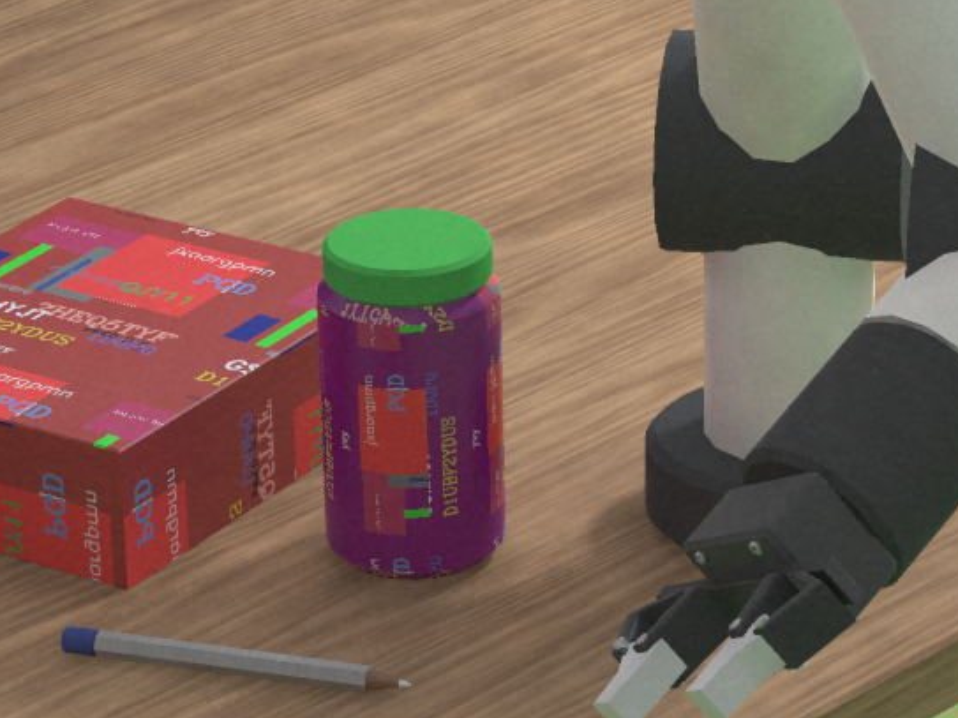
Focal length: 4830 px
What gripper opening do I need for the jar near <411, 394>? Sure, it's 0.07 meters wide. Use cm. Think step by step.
Actual size ≈ 7.0 cm, as given
There's nothing to calculate: the width is 7.0 cm.
